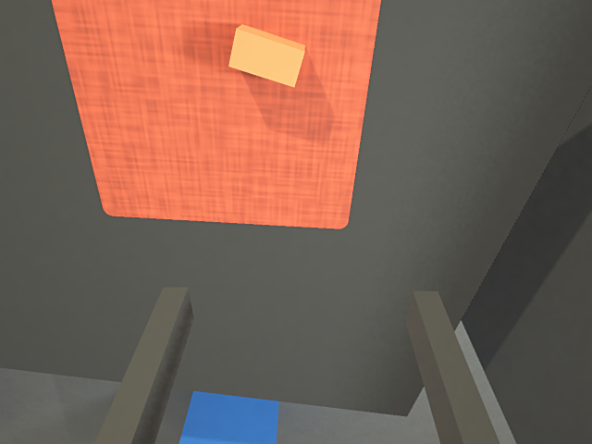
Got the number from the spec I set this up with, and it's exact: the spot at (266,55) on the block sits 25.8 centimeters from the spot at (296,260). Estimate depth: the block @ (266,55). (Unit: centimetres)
33.7
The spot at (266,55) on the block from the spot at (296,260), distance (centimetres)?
25.8
